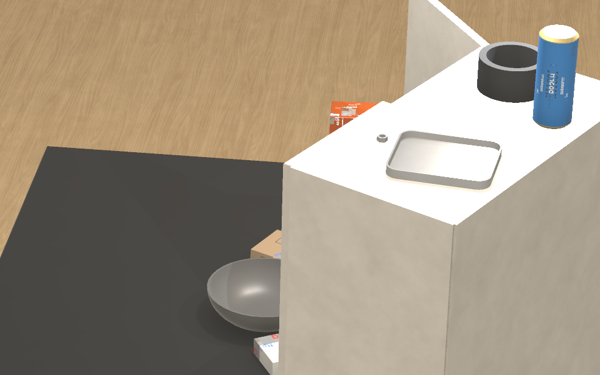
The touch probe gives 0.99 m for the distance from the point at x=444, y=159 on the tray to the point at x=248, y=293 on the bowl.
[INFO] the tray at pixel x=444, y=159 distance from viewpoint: 4.31 m
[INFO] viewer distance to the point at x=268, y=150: 7.75 m
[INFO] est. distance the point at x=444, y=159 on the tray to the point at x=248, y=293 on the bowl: 0.99 m
